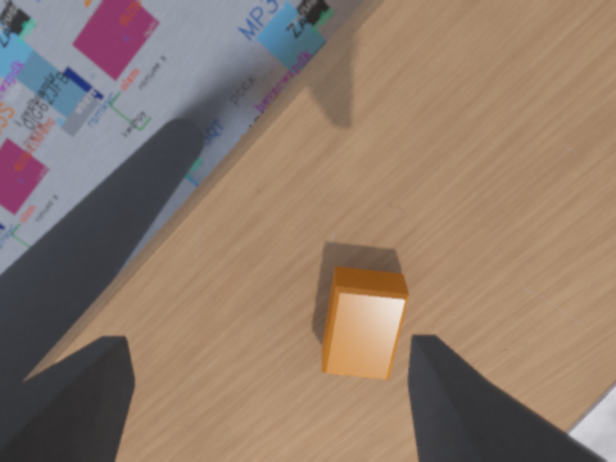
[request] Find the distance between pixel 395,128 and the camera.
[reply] 15.5 cm
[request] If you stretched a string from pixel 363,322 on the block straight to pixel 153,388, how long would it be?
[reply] 8.9 cm
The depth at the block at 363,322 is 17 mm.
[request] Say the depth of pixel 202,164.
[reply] 106.2 cm
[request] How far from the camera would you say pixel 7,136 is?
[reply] 104.5 cm
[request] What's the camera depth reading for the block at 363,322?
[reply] 17 mm can't be right. It looks like about 16.6 cm.
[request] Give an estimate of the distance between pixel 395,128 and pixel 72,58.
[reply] 98.8 cm
